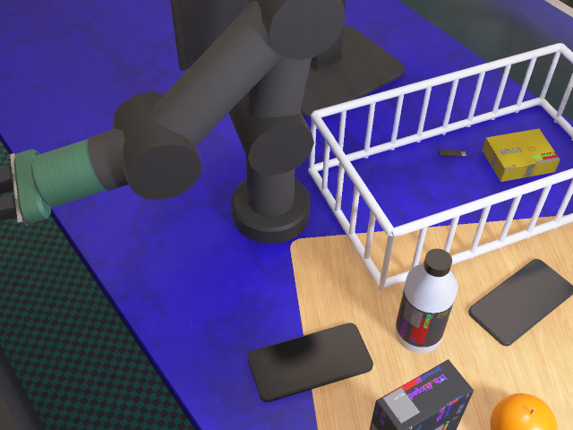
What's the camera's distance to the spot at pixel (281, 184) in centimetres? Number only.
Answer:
95
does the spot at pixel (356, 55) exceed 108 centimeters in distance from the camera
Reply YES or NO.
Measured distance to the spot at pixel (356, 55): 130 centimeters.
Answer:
YES.
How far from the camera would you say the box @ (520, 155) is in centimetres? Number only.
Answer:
111
